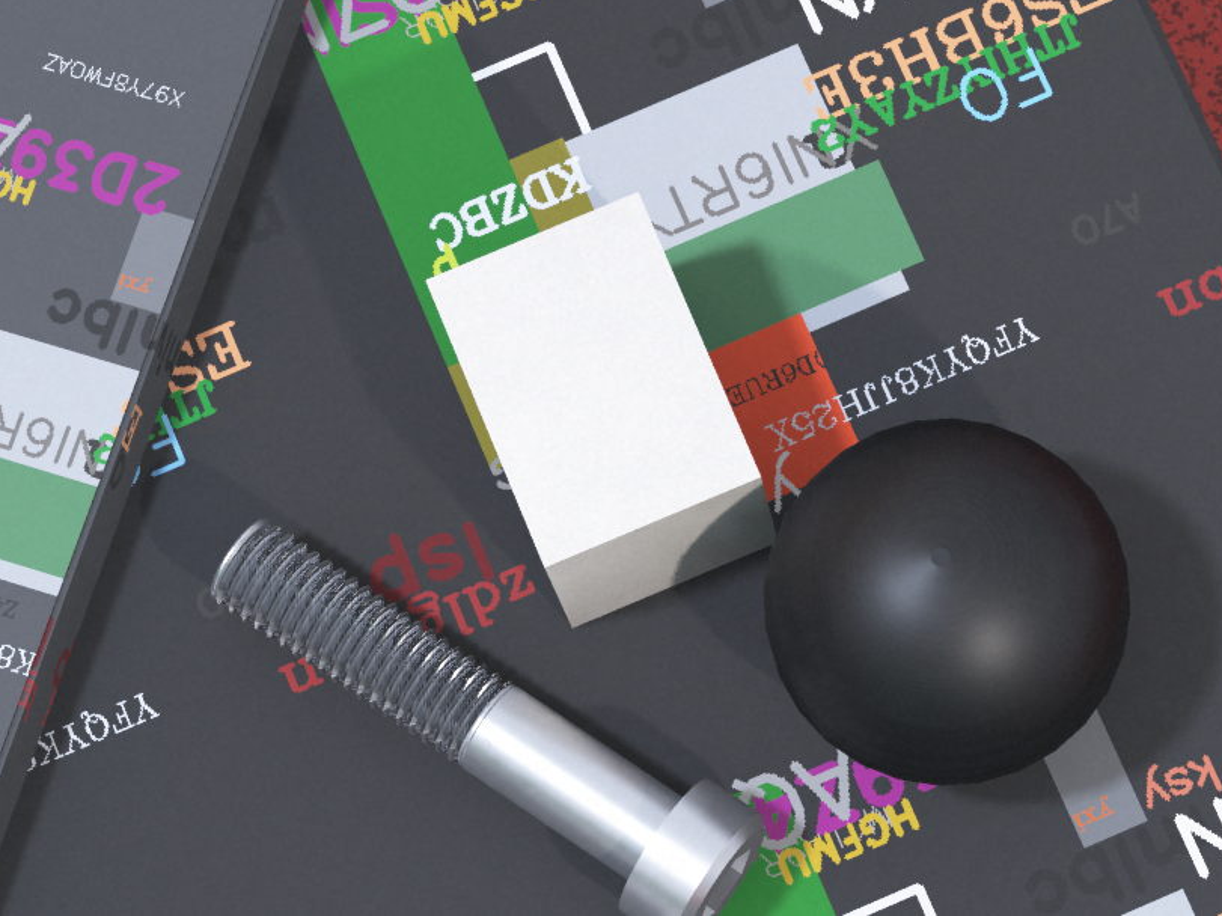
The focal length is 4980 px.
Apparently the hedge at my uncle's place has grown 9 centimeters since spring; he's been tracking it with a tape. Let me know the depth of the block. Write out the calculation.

Real size ~ 3.6 cm
Edge pixels: (497, 454), (711, 365)
Size in the image = sqrt((711 - 497)**2 + (454 - 365)**2) = 232 px
Depth = focal length * real size / size in the image = 4980 * 3.6 / 232 = 77.3 cm
